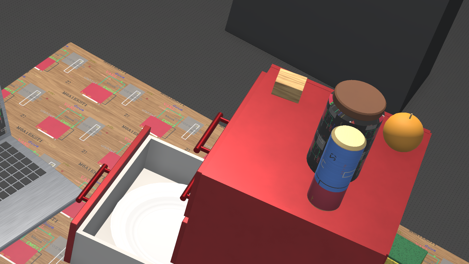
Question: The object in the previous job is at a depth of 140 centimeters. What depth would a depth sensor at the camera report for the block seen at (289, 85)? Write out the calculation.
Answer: Actual size: about 4.8 cm
Endpoints: (275, 80), (302, 90)
Size in the image = sqrt((302 - 275)^2 + (90 - 80)^2) = 29 px
Focal length: about 980 px
Distance from the camera = focal length * actual size / size in the image = 980 * 4.8 / 29 = 162.2 cm
